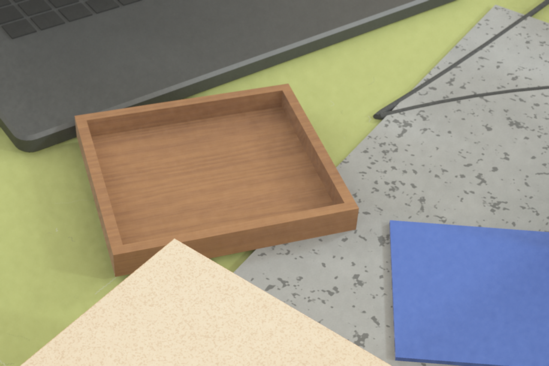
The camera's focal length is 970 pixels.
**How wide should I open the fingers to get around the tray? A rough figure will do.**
I'd say 5 in.

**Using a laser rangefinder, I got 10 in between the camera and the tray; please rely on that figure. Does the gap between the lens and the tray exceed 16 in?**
nope

